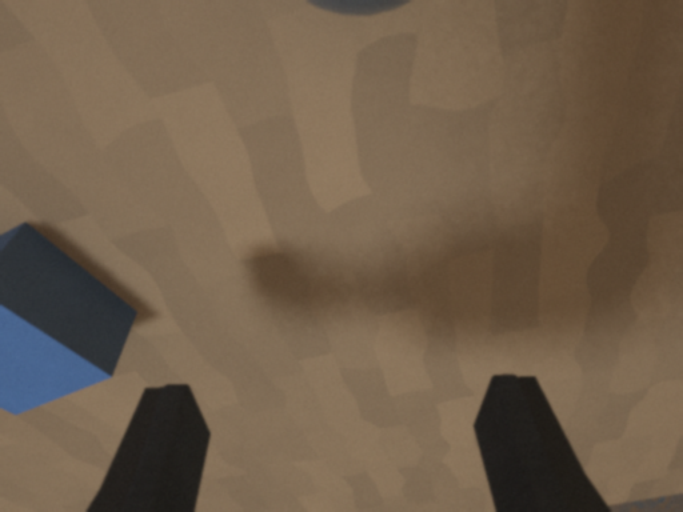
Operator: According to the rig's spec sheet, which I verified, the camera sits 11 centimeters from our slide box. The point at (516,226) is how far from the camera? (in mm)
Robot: I'd estimate 150 mm.
